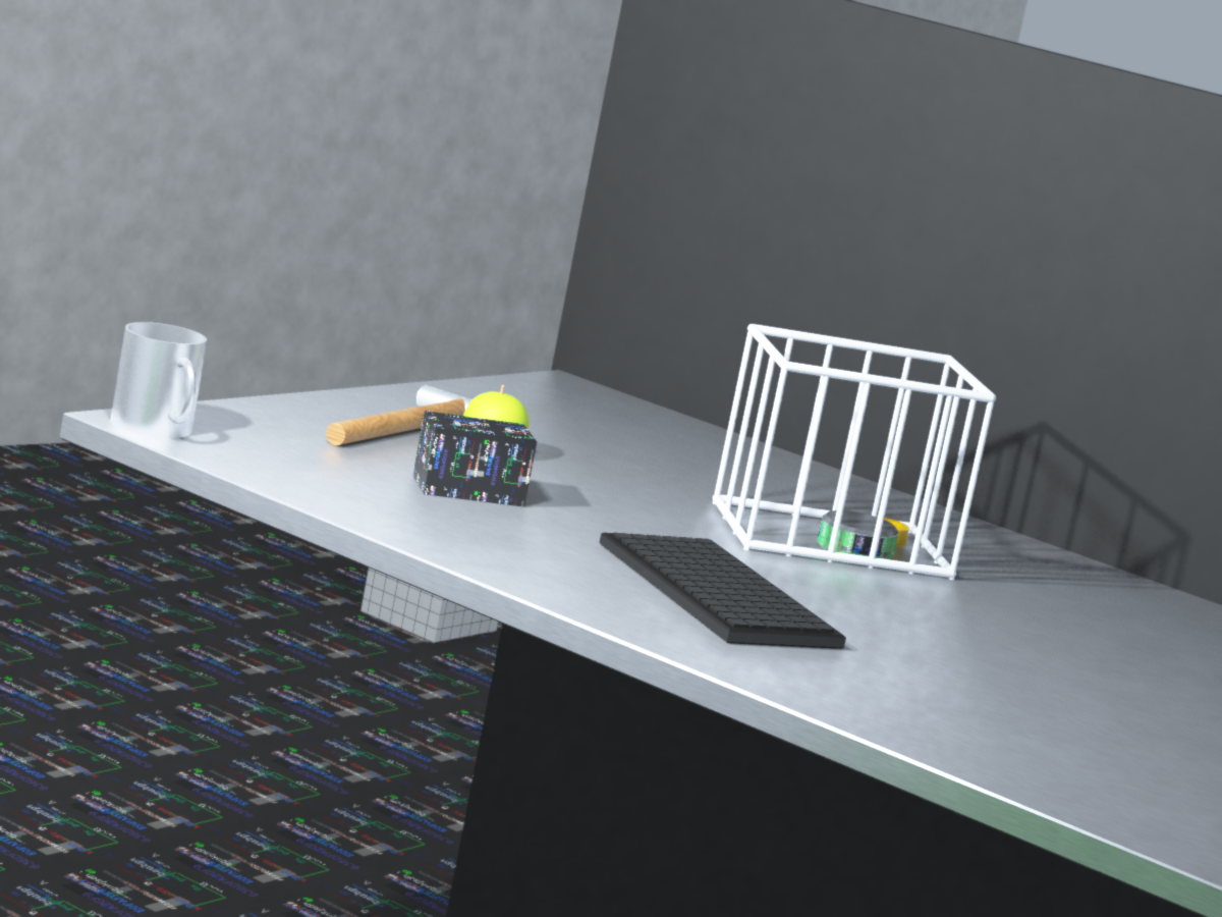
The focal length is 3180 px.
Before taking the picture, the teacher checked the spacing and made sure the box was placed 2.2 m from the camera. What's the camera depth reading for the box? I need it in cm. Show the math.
Depth = 220.0 cm (from the question)
No estimate is needed, so the answer is 220.0 cm.
